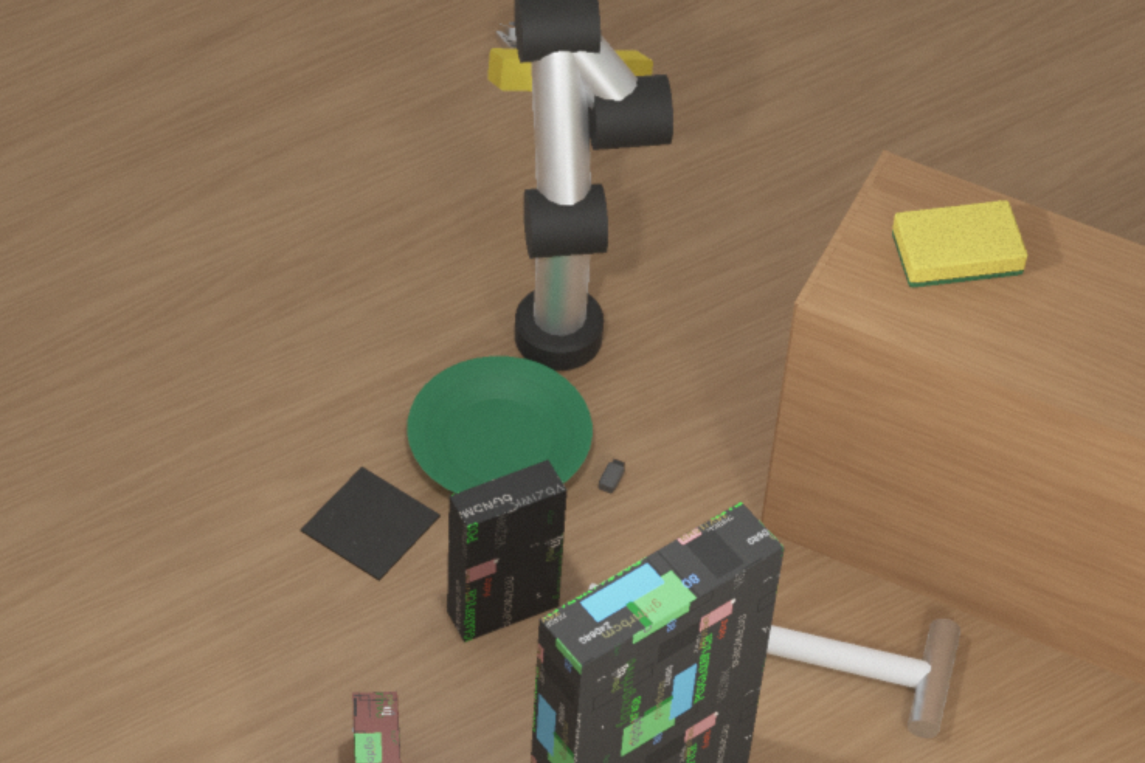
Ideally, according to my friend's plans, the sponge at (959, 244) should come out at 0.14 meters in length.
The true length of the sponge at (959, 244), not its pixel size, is 0.1 meters.
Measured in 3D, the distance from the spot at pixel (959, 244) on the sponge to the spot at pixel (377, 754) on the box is 0.64 meters.
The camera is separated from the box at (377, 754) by 2.6 meters.
